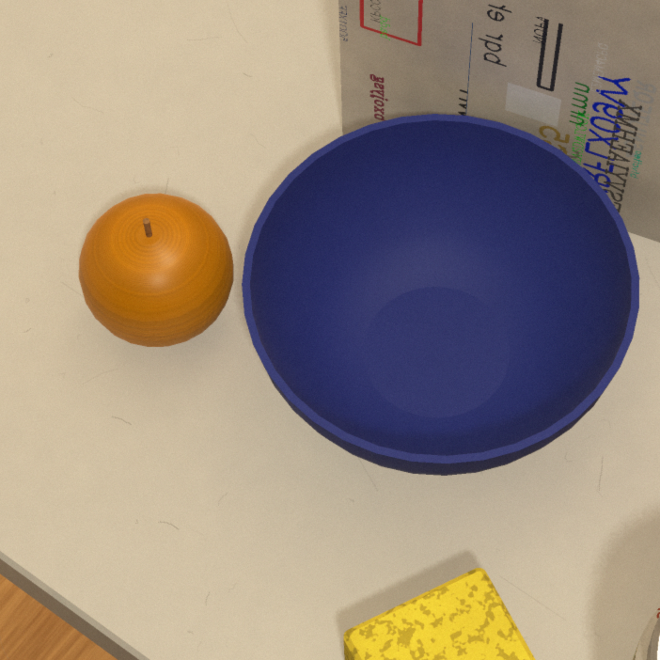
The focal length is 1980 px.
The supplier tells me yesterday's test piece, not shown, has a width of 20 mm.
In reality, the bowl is 146 mm wide.
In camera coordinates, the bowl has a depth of 789 mm.
